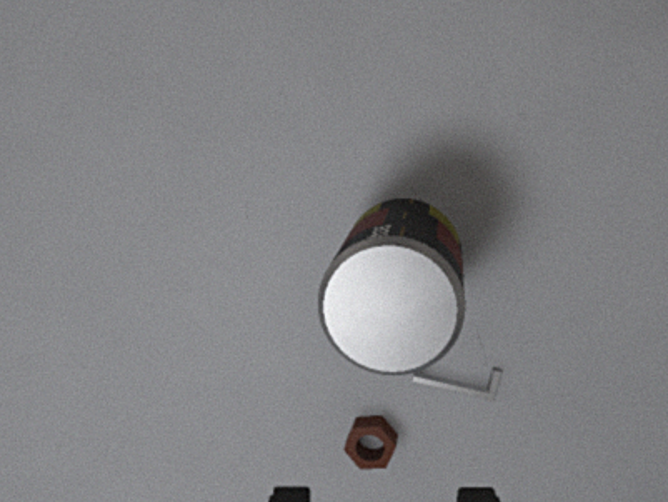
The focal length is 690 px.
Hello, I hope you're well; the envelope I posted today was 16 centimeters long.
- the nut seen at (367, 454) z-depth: 48 centimeters.
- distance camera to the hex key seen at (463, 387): 45 centimeters.
